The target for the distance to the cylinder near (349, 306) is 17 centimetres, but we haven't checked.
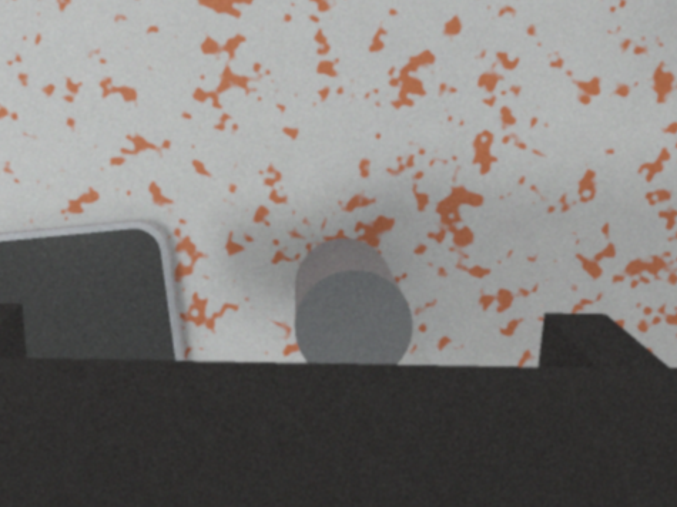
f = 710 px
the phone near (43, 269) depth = 23.7 centimetres
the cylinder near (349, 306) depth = 20.6 centimetres
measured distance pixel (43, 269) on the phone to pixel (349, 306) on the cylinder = 11 centimetres
